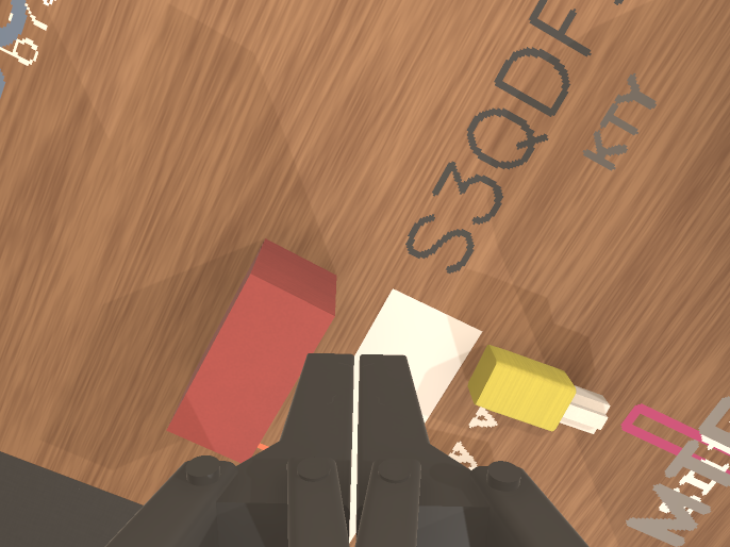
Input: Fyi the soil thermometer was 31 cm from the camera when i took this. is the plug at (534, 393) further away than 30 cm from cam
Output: No
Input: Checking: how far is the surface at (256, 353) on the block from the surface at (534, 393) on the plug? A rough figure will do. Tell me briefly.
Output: Around 9 cm.
